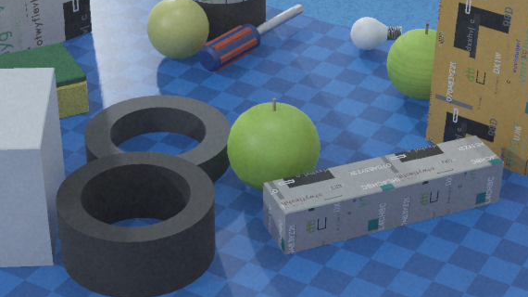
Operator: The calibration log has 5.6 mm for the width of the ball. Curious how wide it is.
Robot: That 5.6 mm doesn't fit this picture. I'd estimate 5.6 centimetres.
